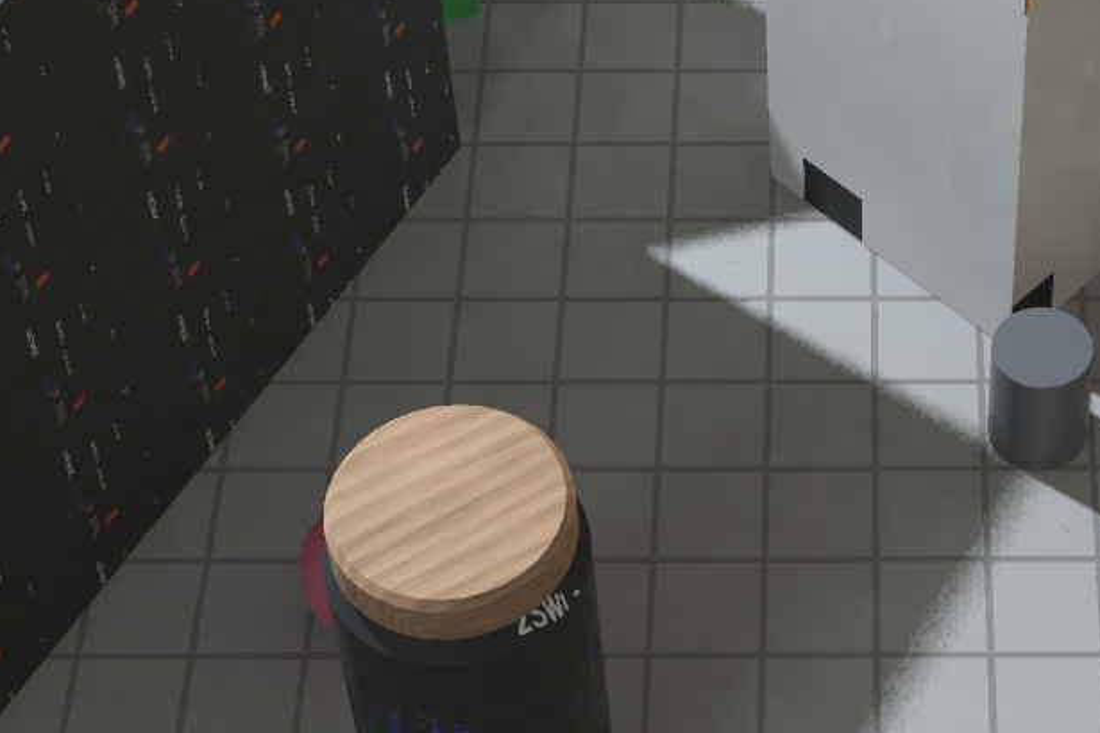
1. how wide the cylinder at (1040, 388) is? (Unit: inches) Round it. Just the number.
1
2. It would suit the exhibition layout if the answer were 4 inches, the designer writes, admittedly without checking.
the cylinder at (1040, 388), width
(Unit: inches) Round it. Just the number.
1
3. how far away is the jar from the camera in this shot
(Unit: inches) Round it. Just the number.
28
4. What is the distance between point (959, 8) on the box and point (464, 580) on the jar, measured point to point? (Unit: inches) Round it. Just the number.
9
